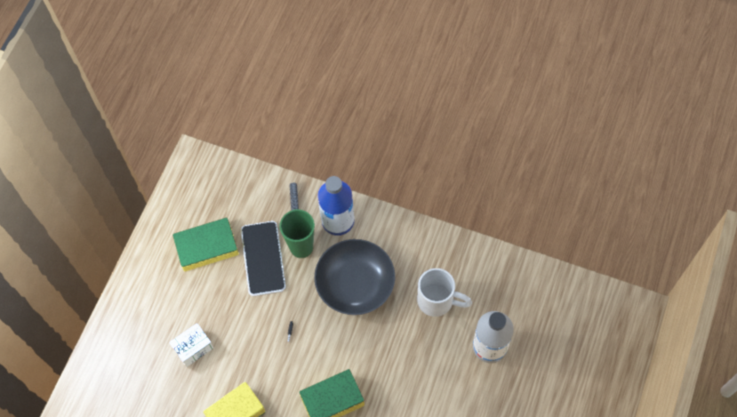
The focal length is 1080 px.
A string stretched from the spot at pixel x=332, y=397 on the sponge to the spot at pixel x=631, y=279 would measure 107 cm.
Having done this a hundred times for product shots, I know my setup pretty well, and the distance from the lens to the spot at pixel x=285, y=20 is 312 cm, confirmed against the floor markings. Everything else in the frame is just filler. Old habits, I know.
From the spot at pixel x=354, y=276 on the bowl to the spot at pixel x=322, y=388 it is 24 cm.
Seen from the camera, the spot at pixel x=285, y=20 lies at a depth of 312 cm.
